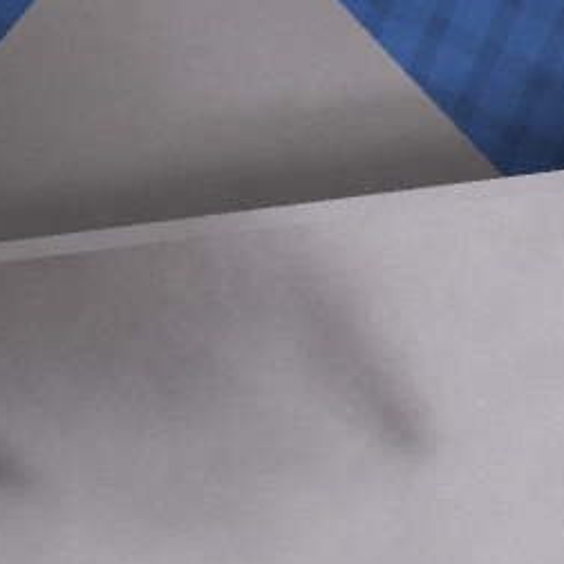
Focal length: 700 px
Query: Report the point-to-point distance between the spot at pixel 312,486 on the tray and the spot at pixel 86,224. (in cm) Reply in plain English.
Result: approx 9 cm
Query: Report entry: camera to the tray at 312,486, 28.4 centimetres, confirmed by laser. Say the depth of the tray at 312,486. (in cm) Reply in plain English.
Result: 28.4 cm.
